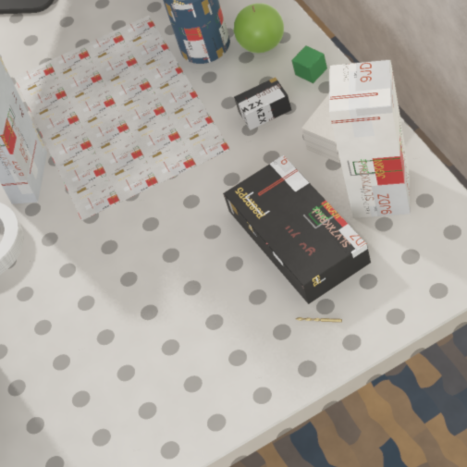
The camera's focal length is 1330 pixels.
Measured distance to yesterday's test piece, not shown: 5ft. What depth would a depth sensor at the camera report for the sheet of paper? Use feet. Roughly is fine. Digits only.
6

